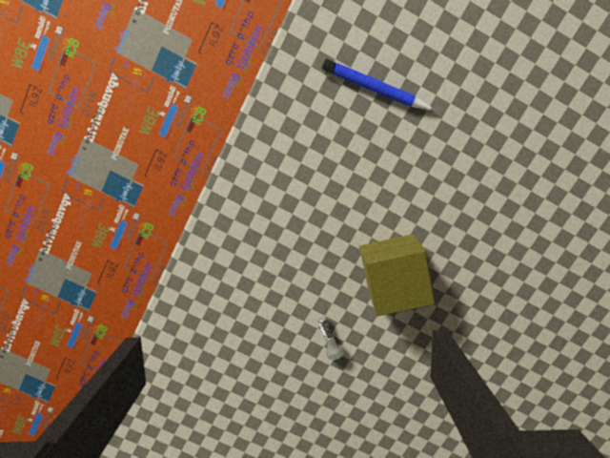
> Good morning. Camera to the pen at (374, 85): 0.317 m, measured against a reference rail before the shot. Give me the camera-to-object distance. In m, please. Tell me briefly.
0.317 m, as you mentioned.
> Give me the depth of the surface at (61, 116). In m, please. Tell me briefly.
1.118 m.
